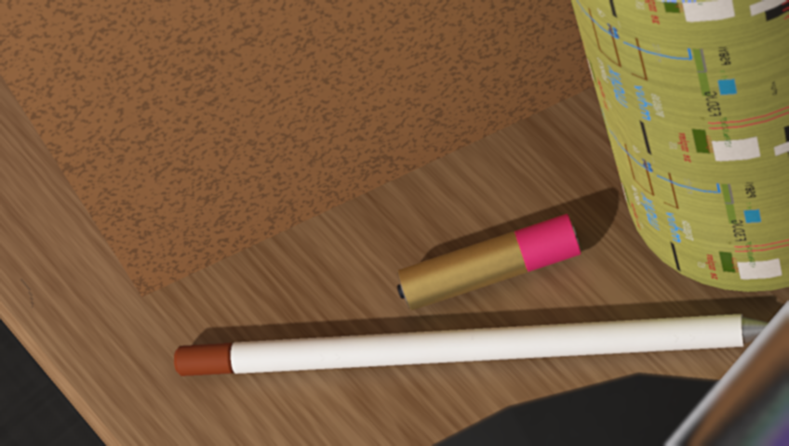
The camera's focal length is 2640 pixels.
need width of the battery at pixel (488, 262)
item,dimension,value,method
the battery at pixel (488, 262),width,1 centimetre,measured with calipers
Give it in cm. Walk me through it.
Physical size: about 1.0 cm (given)
So the width is 1.0 cm.
